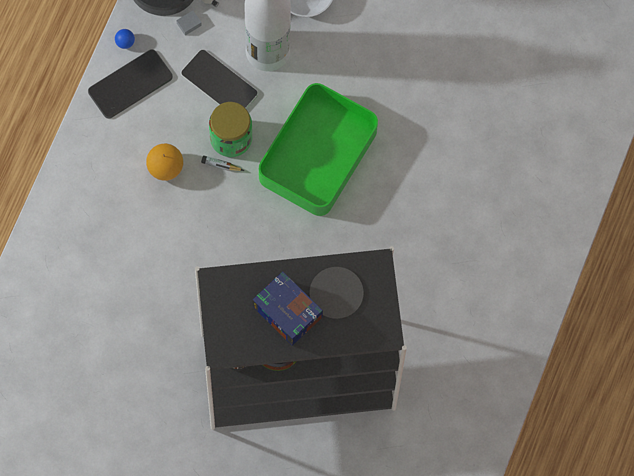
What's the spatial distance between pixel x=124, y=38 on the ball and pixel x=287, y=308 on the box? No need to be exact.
approximately 87 cm
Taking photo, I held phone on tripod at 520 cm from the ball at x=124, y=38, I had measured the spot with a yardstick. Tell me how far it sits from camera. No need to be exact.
520 cm
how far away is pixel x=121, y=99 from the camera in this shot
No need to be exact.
approximately 519 cm
